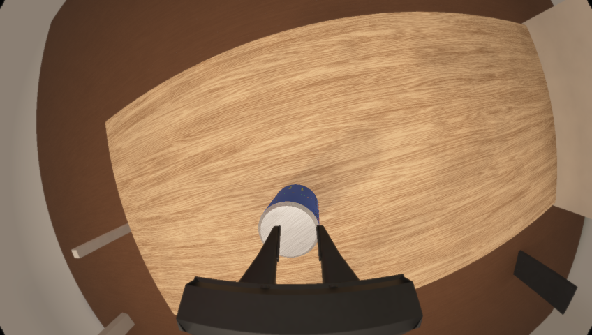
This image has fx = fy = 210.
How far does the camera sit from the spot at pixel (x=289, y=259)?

35.8 cm

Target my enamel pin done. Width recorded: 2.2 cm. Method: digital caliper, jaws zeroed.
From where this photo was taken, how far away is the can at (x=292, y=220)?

23.3 cm

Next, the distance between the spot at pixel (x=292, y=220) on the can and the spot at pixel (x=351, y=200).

14 cm

